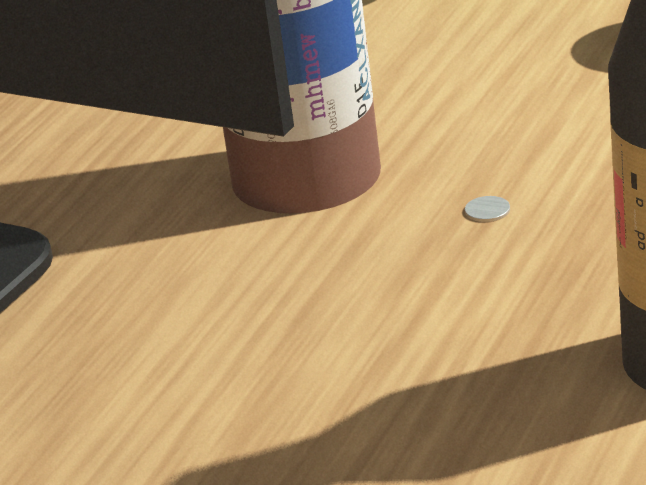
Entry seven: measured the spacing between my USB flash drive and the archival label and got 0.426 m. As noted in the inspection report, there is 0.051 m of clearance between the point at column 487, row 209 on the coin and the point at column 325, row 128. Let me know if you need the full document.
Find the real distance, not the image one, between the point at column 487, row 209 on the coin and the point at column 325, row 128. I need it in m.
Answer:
0.051 m.
